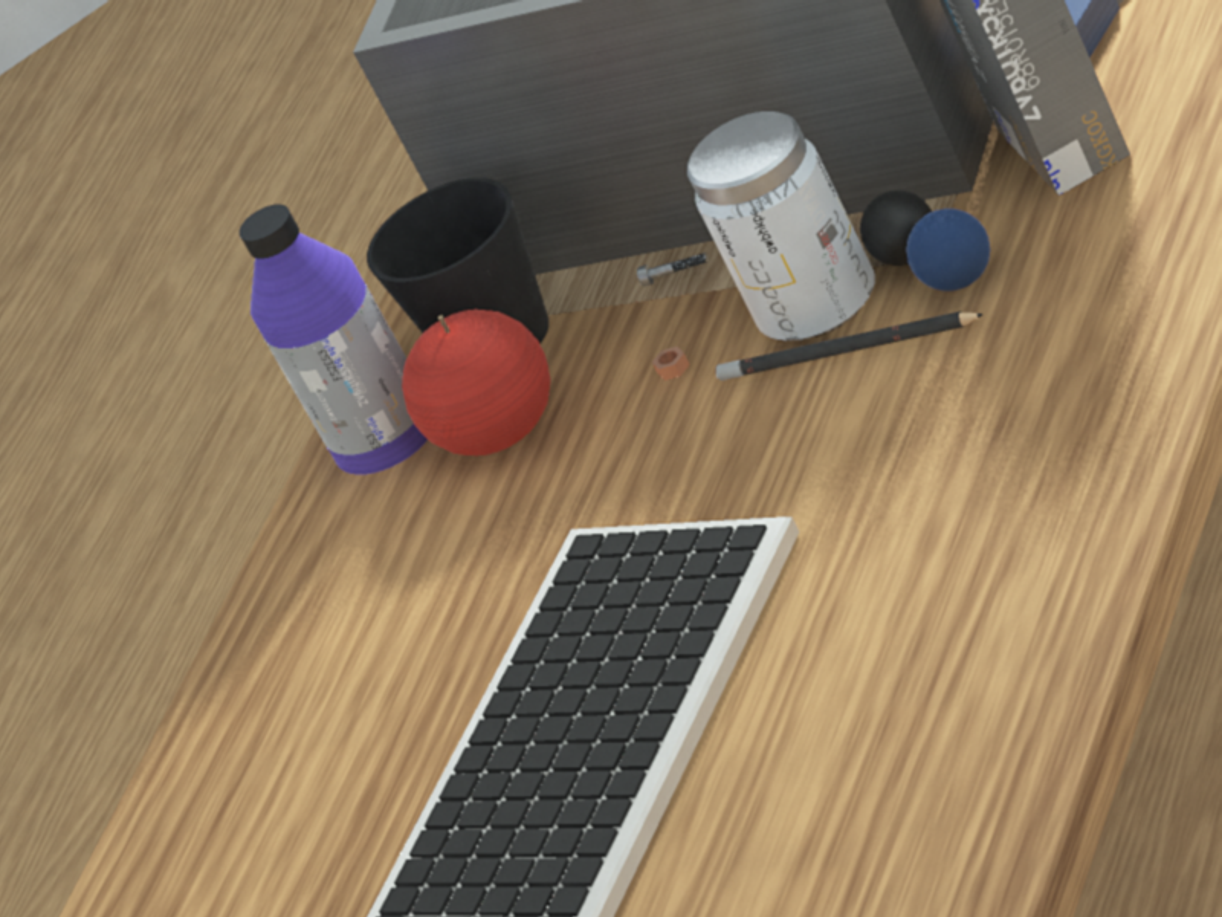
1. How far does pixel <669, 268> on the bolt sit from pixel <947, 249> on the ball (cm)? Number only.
20
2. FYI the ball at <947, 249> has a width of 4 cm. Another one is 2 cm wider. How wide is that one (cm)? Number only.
6
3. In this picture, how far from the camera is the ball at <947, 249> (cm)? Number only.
225
